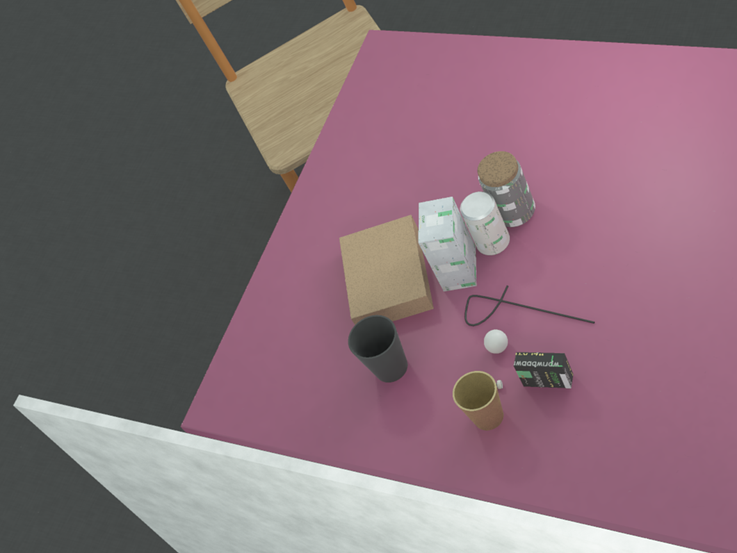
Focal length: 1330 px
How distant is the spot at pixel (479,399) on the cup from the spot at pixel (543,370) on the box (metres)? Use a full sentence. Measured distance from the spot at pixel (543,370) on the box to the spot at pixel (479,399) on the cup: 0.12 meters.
The vector from the spot at pixel (543,370) on the box to the spot at pixel (479,399) on the cup has a length of 0.12 meters.

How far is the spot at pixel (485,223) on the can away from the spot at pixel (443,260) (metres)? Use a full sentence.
Taking depth into account, the spot at pixel (485,223) on the can and the spot at pixel (443,260) are 0.09 meters apart.

